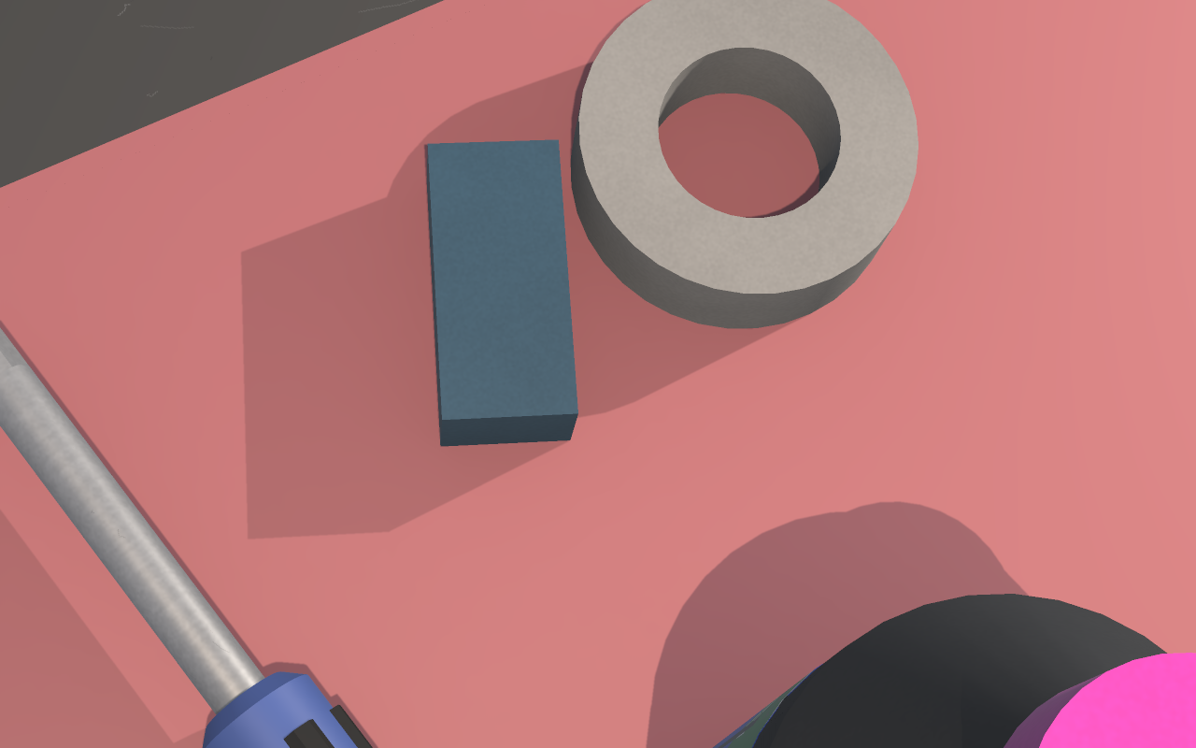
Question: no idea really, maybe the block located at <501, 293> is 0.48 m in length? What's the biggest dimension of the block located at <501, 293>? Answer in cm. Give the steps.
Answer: Depth ≈ 34.4 cm
Opposite edges: (494, 141), (509, 442)
Apparent size = √((509 - 494)² + (442 - 141)²) = 301 px
Focal length ≈ 2010 px
Physical size = depth × apparent size / focal length = 34.4 × 301 / 2010 = 5.2 cm
